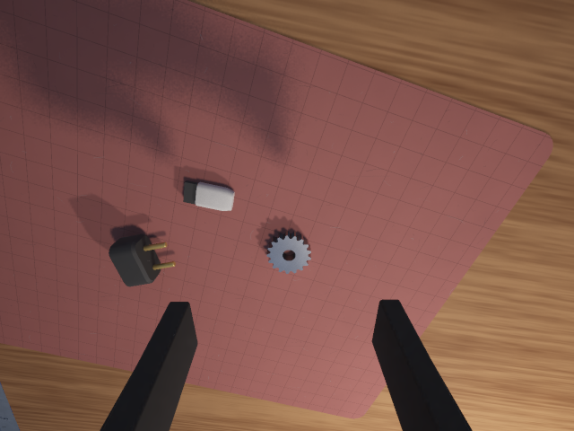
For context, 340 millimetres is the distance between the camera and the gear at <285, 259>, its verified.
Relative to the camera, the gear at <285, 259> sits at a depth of 340 millimetres.
